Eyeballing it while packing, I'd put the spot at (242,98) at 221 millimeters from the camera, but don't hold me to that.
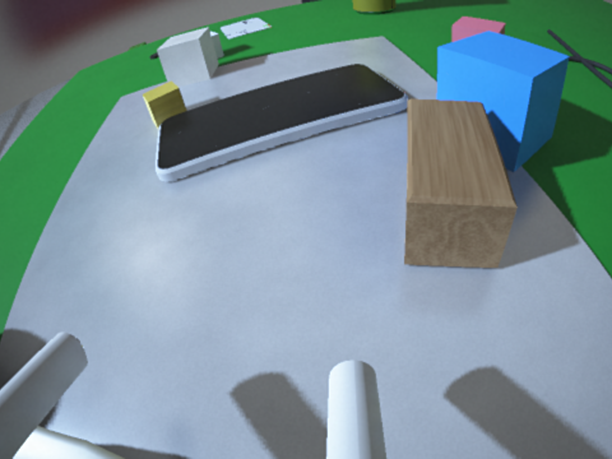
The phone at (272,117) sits 198 millimeters from the camera.
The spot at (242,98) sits 224 millimeters from the camera.
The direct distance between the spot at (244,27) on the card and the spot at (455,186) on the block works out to 423 millimeters.
